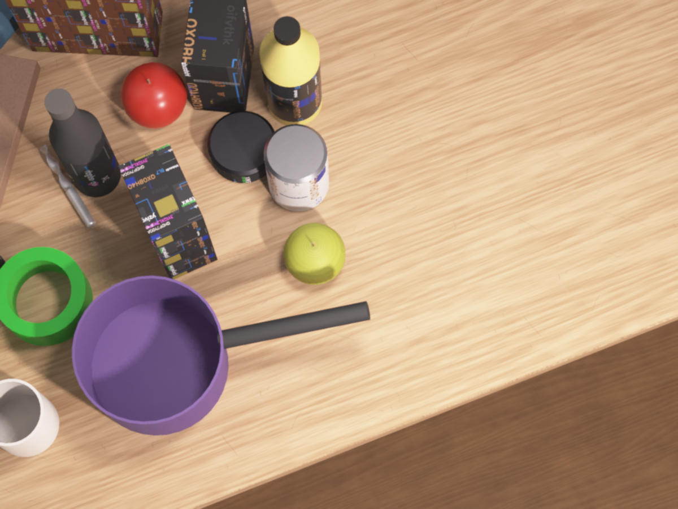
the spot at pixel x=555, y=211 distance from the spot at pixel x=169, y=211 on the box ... 0.5 m
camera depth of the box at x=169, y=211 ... 1.5 m
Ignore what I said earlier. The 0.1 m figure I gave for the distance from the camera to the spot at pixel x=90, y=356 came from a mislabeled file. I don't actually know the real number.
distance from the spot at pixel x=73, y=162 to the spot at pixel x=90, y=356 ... 0.2 m
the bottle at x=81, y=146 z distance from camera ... 1.5 m
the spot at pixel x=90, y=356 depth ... 1.6 m
